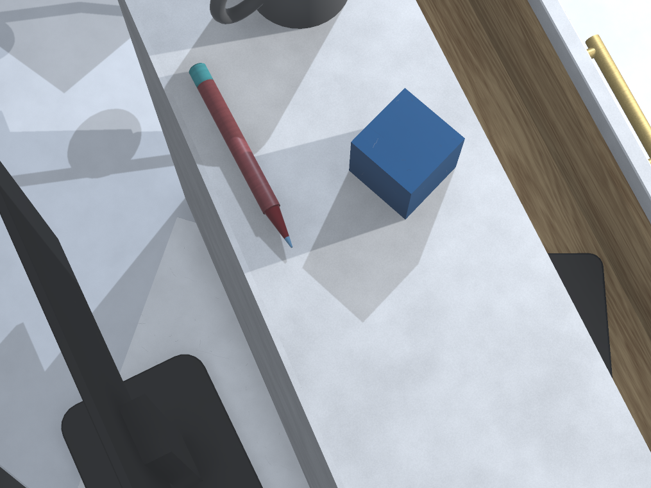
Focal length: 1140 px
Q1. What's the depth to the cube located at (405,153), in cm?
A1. 68 cm

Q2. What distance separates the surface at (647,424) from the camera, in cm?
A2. 79.1 cm

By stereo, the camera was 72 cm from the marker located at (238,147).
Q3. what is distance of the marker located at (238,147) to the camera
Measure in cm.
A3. 72 cm

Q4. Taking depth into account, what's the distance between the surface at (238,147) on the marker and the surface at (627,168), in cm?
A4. 25.6 cm

